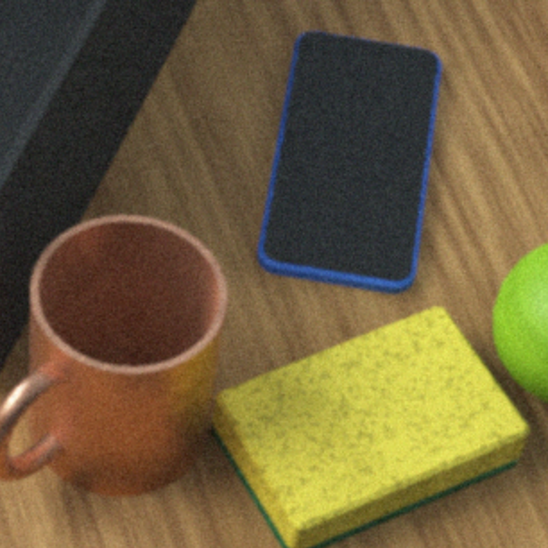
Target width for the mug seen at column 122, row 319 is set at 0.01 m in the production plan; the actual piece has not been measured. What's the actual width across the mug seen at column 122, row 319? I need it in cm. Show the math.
Depth ≈ 78.6 cm
Endpoints: (30, 342), (215, 370)
Apparent size = √((215 - 30)² + (370 - 342)²) = 187 px
Focal length ≈ 2030 px
True size = depth × apparent size / focal length = 78.6 × 187 / 2030 = 7.2 cm
